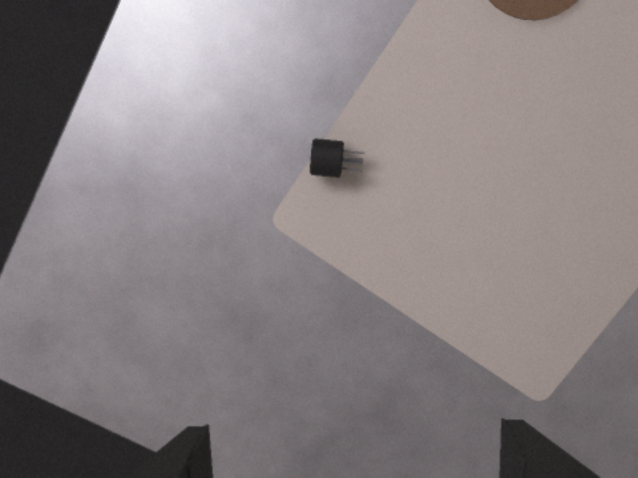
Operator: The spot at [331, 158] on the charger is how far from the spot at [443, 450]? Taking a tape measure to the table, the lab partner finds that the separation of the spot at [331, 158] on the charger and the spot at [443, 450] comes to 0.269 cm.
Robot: Roughly 0.269 meters. The 0.269 cm figure must have the wrong number or unit.
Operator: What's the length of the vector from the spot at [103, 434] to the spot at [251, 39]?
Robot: about 1.073 meters
